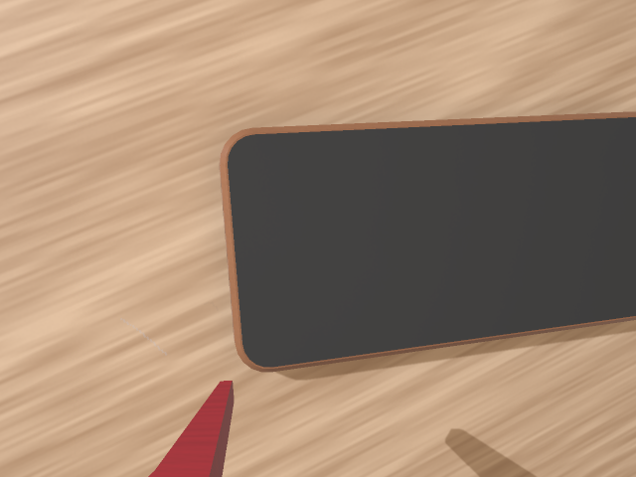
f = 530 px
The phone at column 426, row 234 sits 16cm from the camera.
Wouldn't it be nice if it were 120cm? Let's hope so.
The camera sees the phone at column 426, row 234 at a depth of 16cm.
